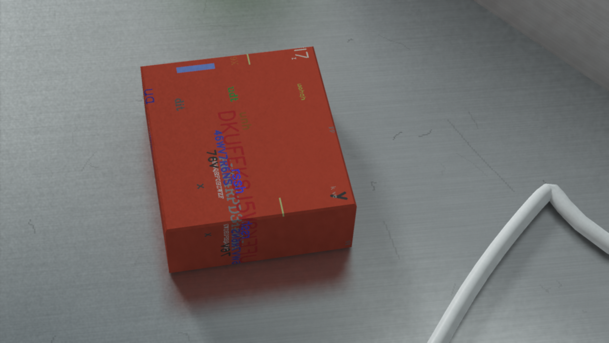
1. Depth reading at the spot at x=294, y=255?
About 456 millimetres.
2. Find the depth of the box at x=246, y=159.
Approximately 448 millimetres.
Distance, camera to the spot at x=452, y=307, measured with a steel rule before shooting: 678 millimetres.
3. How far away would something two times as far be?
It works out to 1356 millimetres.
